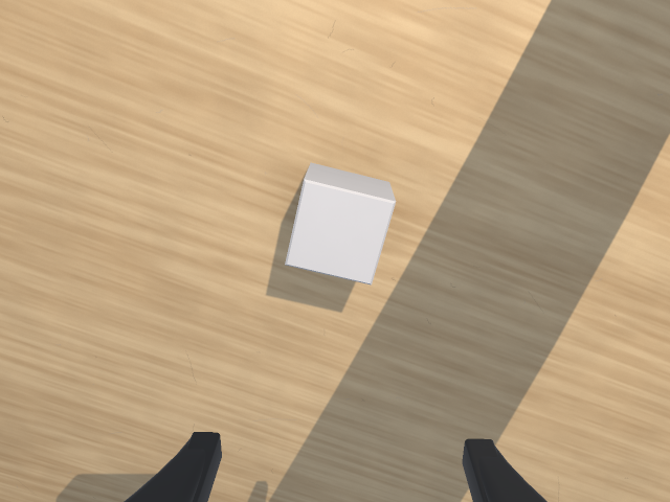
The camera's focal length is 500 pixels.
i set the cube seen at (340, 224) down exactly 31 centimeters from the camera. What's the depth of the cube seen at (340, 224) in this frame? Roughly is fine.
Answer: 31 centimeters
